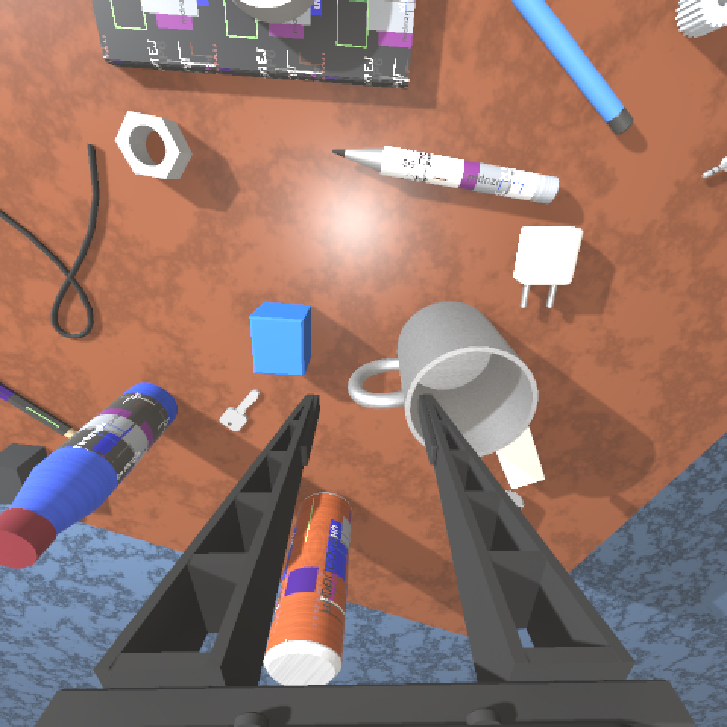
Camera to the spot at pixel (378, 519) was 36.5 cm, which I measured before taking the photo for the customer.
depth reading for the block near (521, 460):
28.8 cm
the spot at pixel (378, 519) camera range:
36.5 cm
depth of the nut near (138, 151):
21.7 cm
